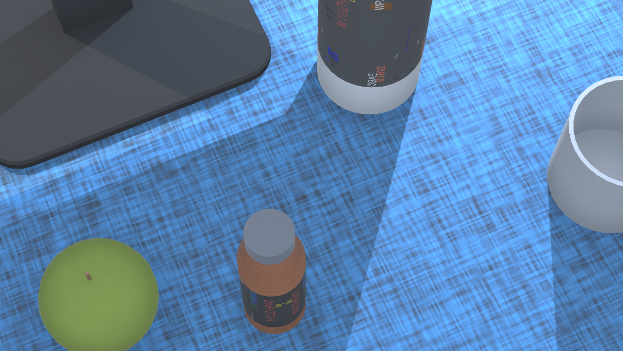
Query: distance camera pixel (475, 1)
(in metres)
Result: 0.89 metres
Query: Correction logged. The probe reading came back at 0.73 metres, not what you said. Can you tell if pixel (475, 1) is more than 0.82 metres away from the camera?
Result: no
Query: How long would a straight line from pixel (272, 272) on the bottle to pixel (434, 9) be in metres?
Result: 0.24 metres
